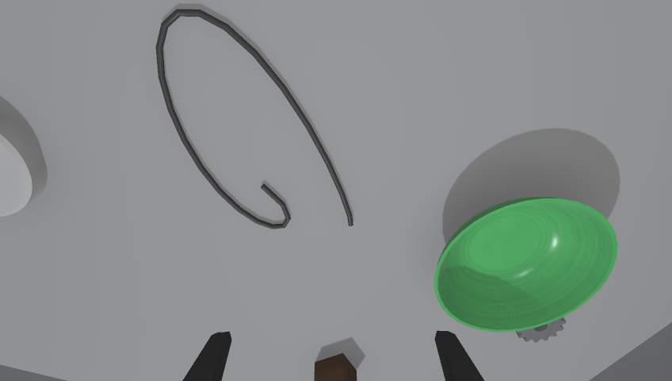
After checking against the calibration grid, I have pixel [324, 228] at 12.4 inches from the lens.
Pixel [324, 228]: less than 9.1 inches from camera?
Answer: Nope
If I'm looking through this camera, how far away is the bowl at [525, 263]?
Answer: Around 13.1 inches
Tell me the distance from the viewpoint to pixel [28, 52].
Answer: Around 9.4 inches
